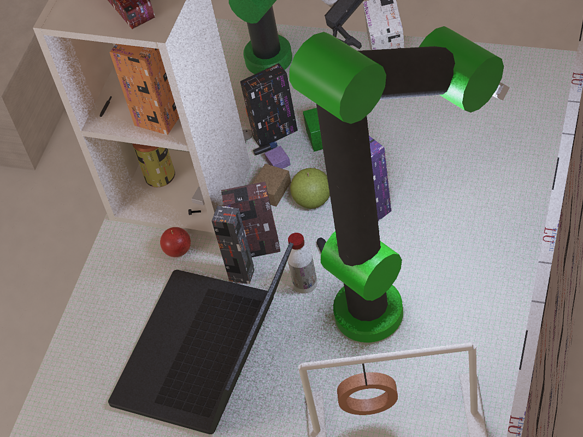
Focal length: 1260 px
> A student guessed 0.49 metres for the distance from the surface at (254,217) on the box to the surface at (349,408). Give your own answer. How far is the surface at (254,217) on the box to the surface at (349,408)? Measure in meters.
0.44 metres.
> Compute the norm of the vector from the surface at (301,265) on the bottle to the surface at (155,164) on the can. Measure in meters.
0.41 metres.
